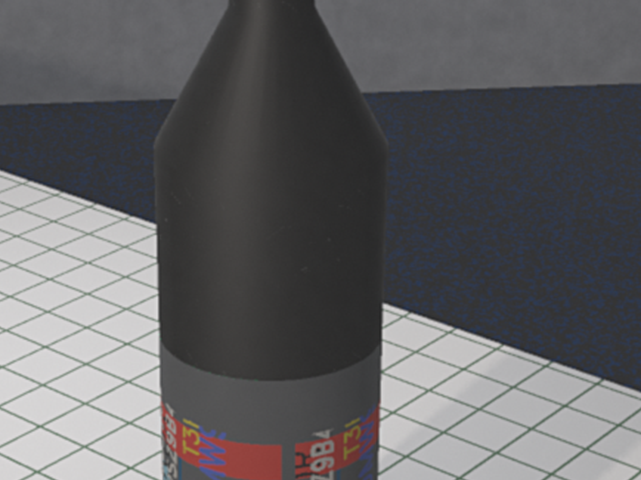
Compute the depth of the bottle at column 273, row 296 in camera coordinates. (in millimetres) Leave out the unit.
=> 657
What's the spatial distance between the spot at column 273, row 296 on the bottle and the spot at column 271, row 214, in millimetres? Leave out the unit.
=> 32
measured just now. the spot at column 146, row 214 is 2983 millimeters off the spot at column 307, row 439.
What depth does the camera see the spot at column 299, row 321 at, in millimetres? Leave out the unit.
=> 662
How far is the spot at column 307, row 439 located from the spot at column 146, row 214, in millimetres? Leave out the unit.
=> 2983
